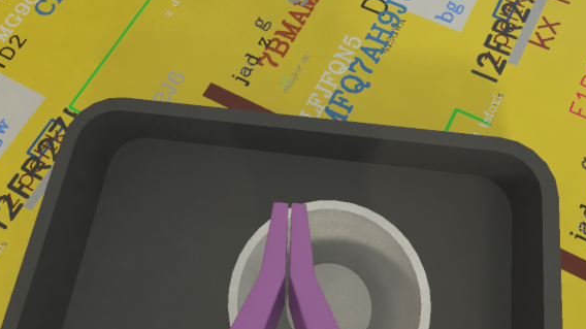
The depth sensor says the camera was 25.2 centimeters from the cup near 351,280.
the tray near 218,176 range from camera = 28.2 centimeters.
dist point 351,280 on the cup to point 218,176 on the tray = 9.9 centimeters.
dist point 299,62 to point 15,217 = 20 centimeters.
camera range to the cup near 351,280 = 25.2 centimeters.
